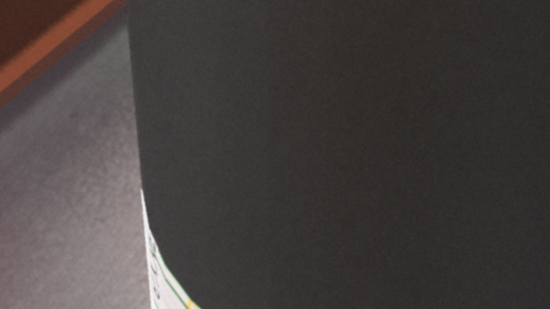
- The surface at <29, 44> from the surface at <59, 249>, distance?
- 80 millimetres
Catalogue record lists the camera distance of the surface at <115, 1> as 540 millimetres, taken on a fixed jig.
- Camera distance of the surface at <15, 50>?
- 521 millimetres
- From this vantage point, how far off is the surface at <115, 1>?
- 540 millimetres
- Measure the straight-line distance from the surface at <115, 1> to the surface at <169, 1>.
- 334 millimetres
